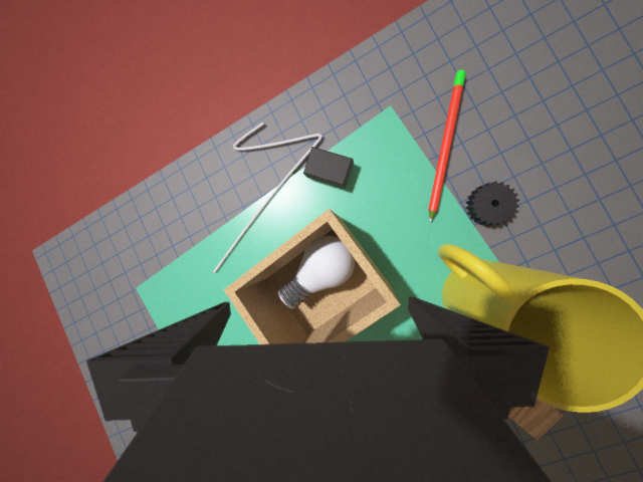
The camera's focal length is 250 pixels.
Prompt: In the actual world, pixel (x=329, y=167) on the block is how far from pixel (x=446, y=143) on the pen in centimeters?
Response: approx. 11.3 centimetres

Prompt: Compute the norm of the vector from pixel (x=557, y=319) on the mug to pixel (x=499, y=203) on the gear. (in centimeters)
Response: approx. 10.2 centimetres

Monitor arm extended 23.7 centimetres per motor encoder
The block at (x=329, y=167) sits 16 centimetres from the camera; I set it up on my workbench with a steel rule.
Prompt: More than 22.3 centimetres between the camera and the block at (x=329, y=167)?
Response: no

